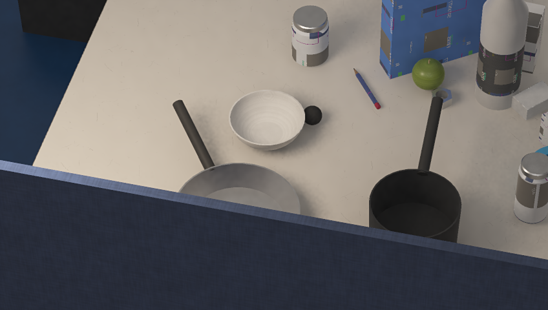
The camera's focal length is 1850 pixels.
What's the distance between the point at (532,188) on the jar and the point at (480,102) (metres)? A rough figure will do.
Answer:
approximately 0.3 metres
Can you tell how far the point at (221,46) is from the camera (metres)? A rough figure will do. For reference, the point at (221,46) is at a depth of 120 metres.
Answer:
I think there's been a mix-up: it looks like 3.8 metres, not 120 metres.
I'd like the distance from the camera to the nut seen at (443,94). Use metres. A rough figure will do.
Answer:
approximately 3.7 metres
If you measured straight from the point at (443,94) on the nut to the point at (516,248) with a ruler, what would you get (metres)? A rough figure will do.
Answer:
approximately 0.4 metres
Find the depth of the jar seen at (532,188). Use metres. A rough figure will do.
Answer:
approximately 3.4 metres
